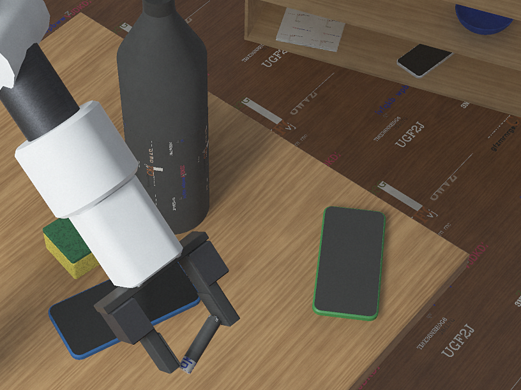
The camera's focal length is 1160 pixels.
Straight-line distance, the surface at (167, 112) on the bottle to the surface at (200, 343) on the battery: 36.6 cm.
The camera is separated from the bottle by 112.4 cm.
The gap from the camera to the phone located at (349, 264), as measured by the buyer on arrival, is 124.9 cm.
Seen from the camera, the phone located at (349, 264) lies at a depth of 124.9 cm.
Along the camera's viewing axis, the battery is 81.9 cm out.
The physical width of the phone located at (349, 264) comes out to 6.9 cm.
